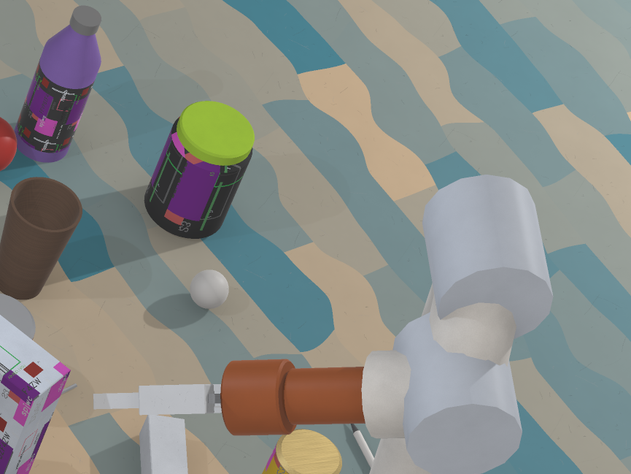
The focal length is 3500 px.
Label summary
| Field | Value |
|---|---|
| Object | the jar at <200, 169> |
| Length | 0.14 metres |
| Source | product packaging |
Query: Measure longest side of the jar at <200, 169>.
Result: 0.14 metres
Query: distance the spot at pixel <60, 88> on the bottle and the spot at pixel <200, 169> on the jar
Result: 0.16 metres
